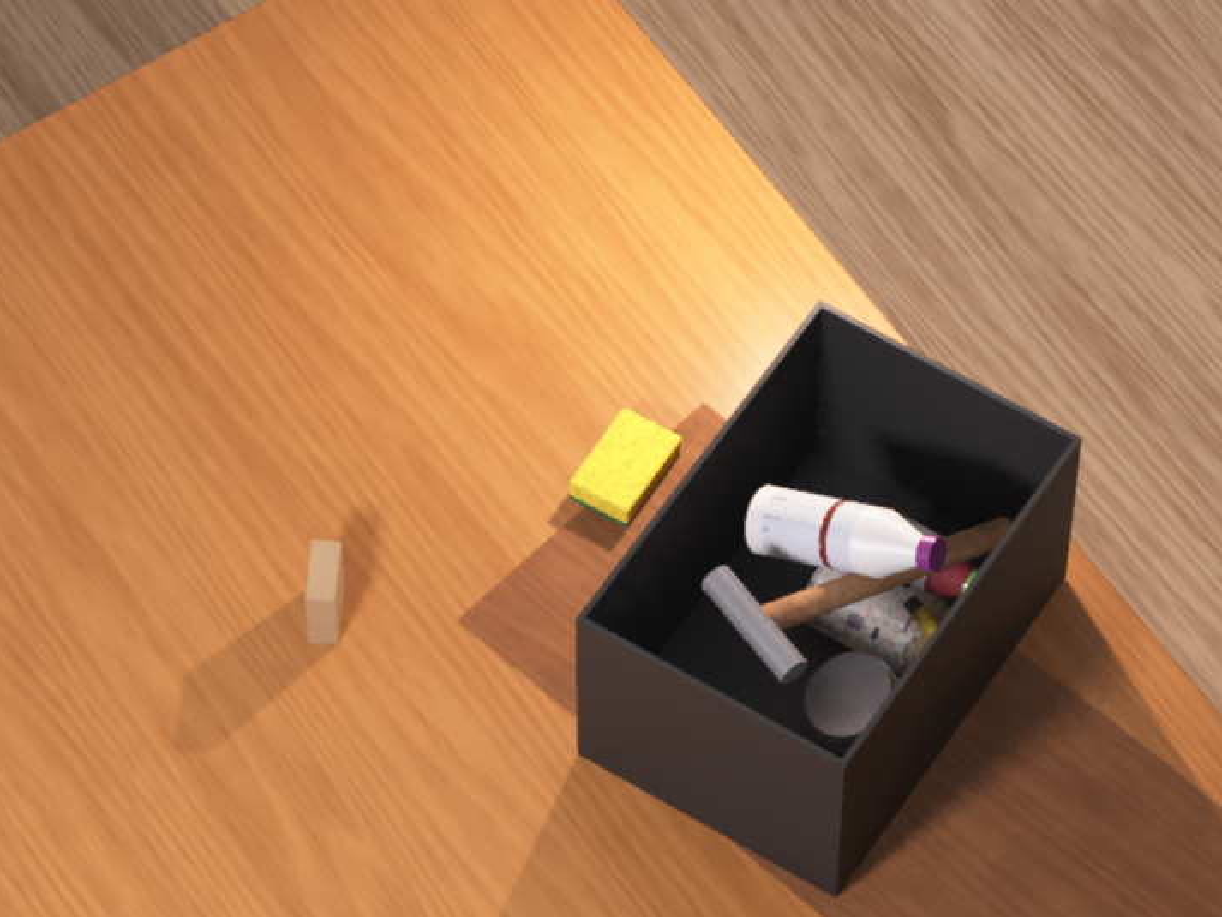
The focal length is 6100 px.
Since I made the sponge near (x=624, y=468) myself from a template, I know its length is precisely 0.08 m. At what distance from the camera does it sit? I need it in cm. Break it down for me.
True size: about 8.0 cm (from the question)
Endpoints: (594, 510), (656, 425)
Size in pixels = sqrt((656 - 594)^2 + (510 - 425)^2) = 105 px
Depth = focal length * true size / size in pixels = 6100 * 8.0 / 105 = 464.8 cm
